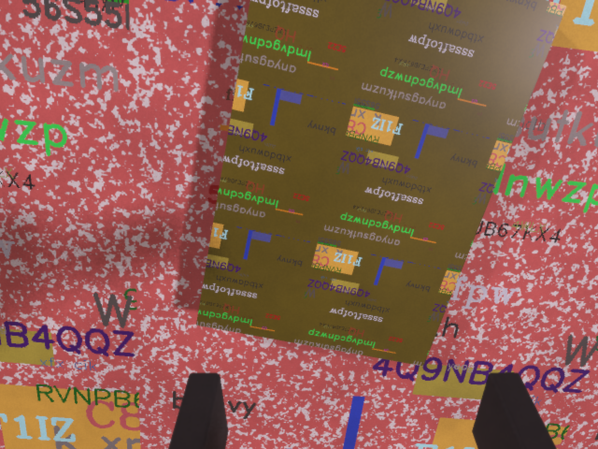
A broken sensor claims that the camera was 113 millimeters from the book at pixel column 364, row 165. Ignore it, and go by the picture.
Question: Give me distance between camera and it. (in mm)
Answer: 198 millimeters.

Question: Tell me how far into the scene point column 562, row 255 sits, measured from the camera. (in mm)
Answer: 238 millimeters.

